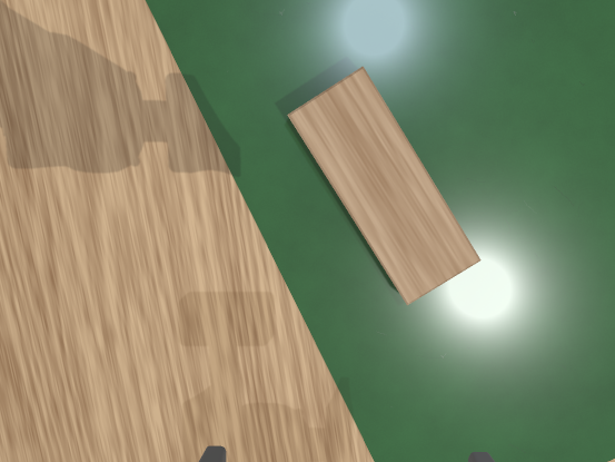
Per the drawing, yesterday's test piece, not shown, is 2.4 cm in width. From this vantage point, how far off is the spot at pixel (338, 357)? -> That's 40.7 cm.
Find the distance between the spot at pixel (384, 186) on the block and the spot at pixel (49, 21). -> About 22.5 cm.
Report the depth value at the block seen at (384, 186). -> The camera is 36.4 cm from the block seen at (384, 186).
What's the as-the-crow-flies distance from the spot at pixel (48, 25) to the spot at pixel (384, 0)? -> Roughly 20.3 cm in a straight line.
